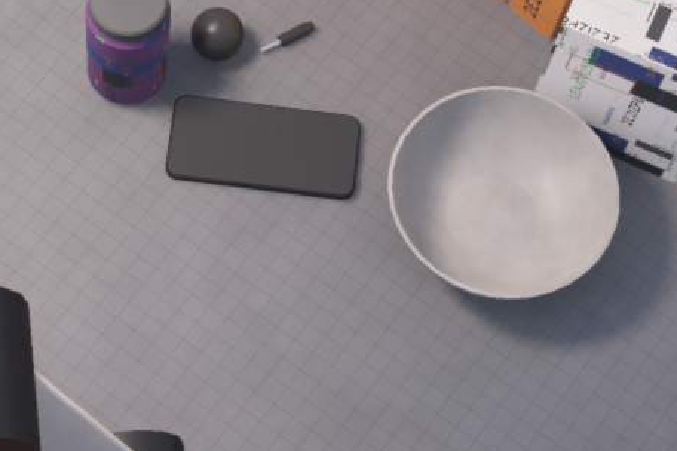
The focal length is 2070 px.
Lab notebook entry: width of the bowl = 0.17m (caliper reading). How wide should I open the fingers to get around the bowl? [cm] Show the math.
True size = 17.0 cm (given)
There's nothing to calculate: the width is 17.0 cm.
